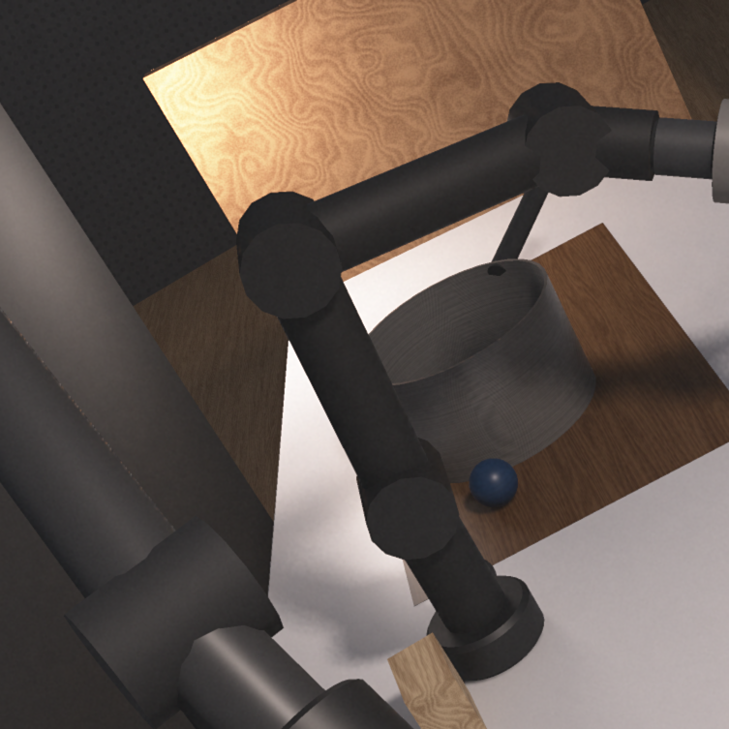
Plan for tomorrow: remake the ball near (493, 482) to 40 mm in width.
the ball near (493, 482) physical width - 41 mm
